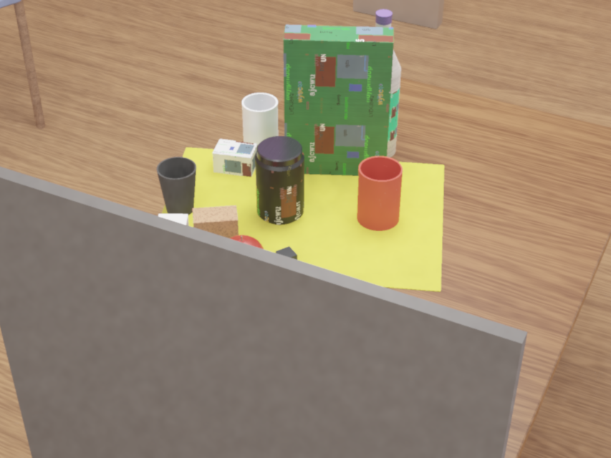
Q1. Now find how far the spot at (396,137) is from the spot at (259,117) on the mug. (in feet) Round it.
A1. 1

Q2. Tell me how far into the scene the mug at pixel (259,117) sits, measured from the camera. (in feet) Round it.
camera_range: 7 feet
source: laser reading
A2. 7

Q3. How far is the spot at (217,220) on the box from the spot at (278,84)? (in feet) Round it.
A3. 6

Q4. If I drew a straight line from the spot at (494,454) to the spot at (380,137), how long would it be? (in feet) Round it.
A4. 3

